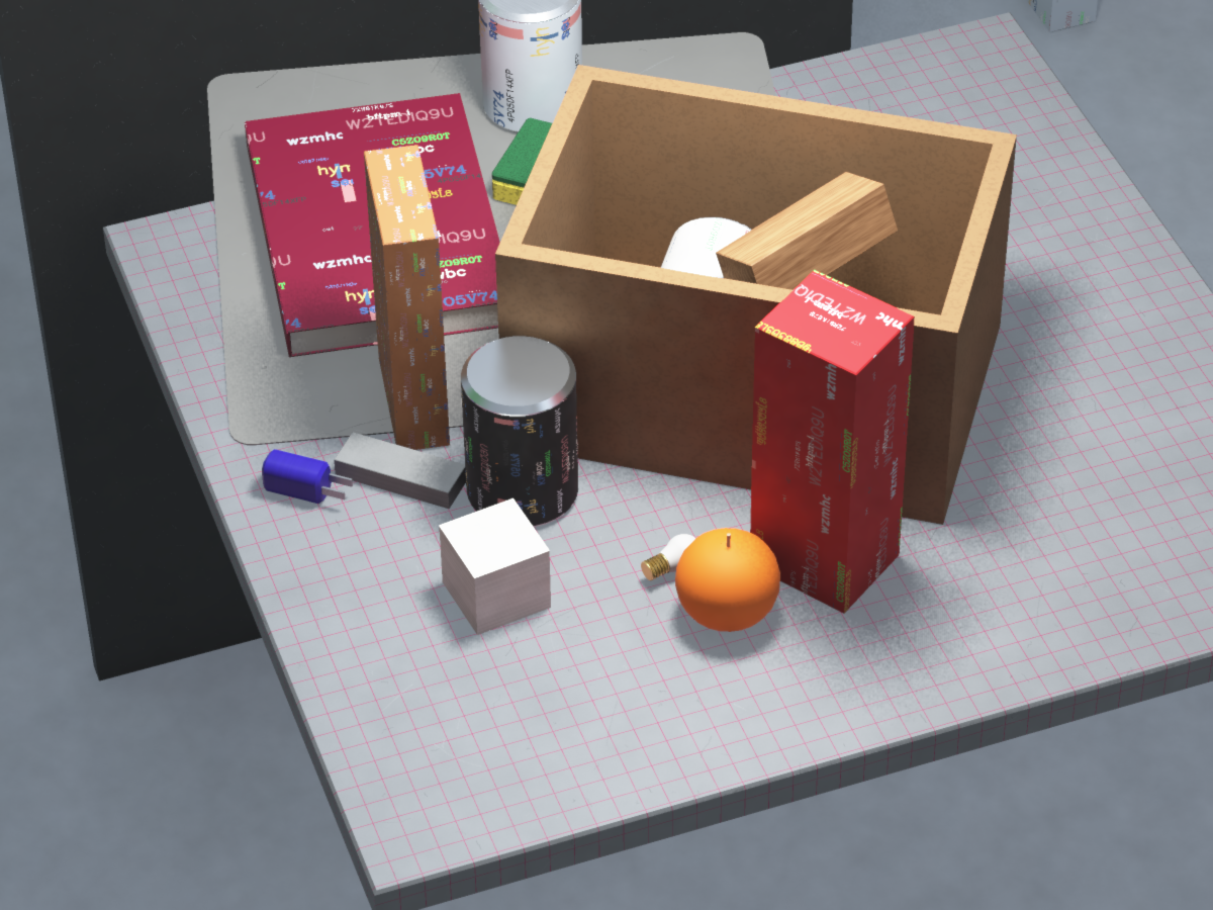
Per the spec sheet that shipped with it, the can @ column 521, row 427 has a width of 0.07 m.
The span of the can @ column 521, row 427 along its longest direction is 0.11 m.
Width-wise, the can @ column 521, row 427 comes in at 0.07 m.
